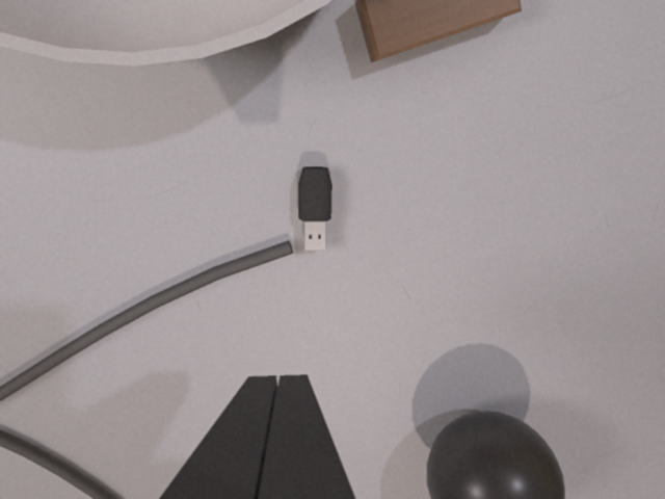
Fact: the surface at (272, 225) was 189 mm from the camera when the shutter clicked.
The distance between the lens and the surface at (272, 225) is 189 mm.
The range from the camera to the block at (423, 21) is 154 mm.
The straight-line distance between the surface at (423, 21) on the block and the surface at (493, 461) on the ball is 164 mm.
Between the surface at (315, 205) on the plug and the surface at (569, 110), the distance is 106 mm.
